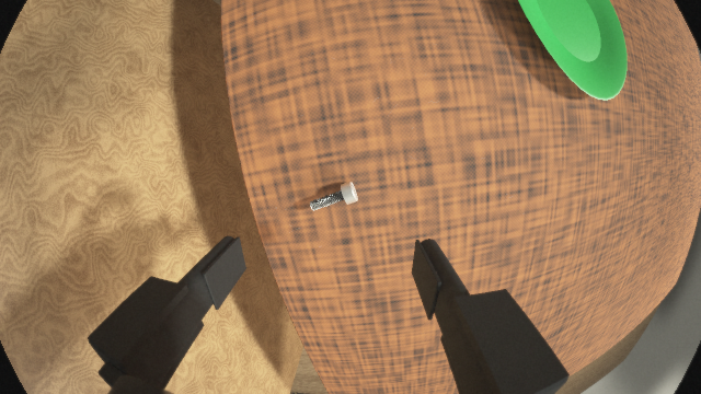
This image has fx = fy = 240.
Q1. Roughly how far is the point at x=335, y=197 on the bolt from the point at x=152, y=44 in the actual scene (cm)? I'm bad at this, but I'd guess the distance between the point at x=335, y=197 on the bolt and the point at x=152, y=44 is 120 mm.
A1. 36.6cm

